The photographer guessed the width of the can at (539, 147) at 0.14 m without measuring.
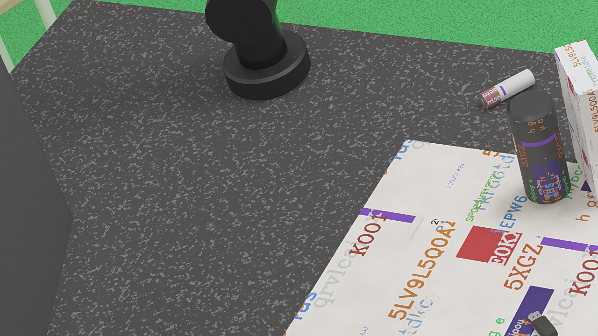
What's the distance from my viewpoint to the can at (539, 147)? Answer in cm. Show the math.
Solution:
Real size: about 5.2 cm
Edges: (516, 152), (562, 142)
Size in pixels = sqrt((562 - 516)^2 + (152 - 142)^2) = 47 px
Focal length: about 1820 px
Depth = focal length * real size / size in pixels = 1820 * 5.2 / 47 = 201.4 cm
